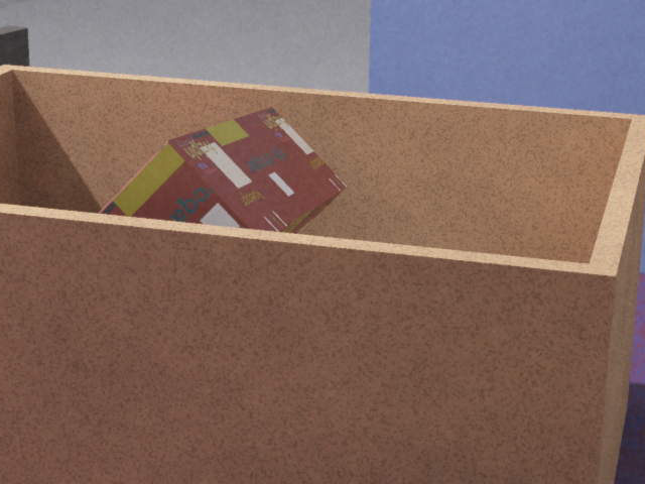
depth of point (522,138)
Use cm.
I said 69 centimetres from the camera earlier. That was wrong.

77.9 centimetres.

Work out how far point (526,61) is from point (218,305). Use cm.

181.7 centimetres.

